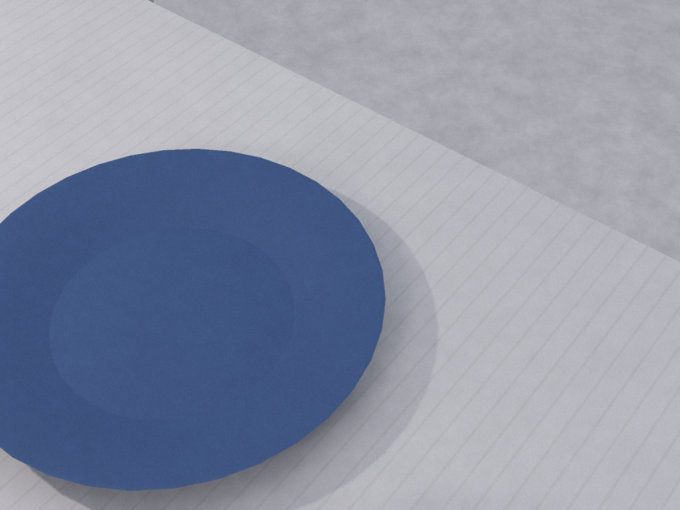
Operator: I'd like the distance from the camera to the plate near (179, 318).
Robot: 59.1 cm
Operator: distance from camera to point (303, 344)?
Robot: 57.3 cm
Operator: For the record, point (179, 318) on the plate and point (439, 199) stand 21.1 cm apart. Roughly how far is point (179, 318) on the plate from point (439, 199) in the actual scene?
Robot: 21.1 cm
